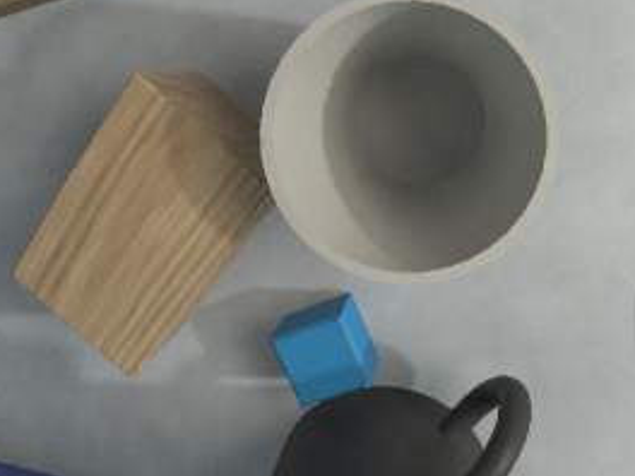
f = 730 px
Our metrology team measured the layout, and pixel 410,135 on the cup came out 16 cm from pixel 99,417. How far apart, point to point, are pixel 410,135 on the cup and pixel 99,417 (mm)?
160
